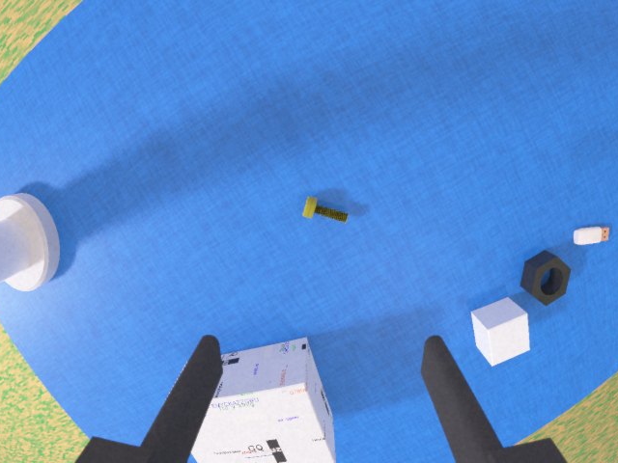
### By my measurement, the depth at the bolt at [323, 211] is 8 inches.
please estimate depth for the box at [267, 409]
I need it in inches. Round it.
Roughly 7 inches.

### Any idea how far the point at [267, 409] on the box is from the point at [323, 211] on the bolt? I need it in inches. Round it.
Roughly 4 inches.

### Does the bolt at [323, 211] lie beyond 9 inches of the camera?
No.

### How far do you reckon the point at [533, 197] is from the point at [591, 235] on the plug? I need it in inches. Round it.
Roughly 2 inches.

